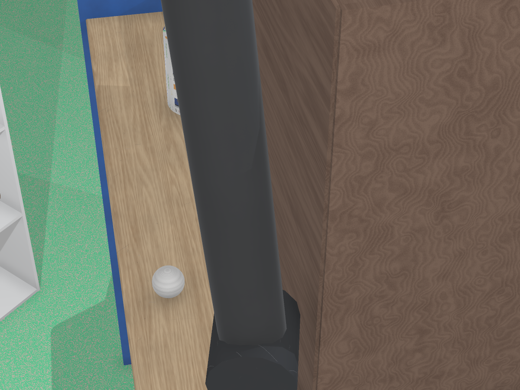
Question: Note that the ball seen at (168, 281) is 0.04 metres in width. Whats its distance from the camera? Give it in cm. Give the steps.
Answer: Real size ≈ 4.0 cm (given)
Edge pixels: (154, 288), (182, 274)
Size in pixels = sqrt((182 - 154)^2 + (288 - 274)^2) = 31 px
Focal length ≈ 1040 px
Distance from the camera = focal length * real size / size in pixels = 1040 * 4.0 / 31 = 134.2 cm
